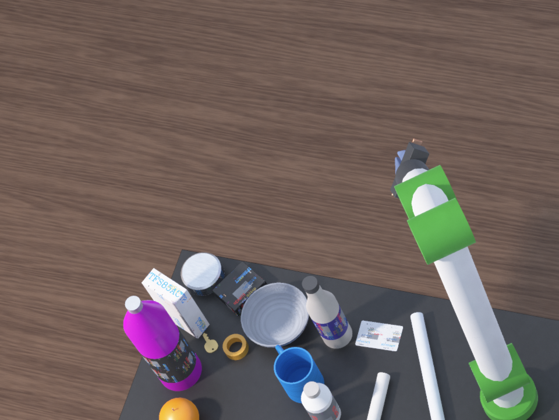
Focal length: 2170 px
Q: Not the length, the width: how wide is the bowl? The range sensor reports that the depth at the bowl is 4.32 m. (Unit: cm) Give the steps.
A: Distance ≈ 432.0 cm (your figure)
Opposite edges: (241, 315), (308, 315)
Size in the image = 308 − 241 = 67 px
Physical size = distance × size in the image / focal length = 432.0 × 67 / 2170 = 13.3 cm
